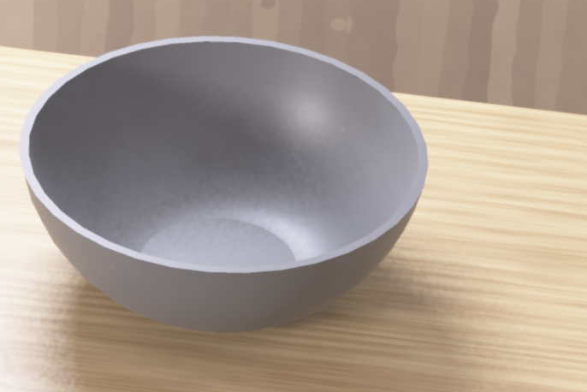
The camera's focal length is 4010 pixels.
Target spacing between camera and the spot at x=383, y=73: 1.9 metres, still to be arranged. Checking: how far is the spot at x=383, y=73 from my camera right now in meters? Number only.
2.01
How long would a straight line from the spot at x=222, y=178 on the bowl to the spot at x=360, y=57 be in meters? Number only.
0.67
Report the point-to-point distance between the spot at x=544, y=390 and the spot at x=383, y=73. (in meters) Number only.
0.75
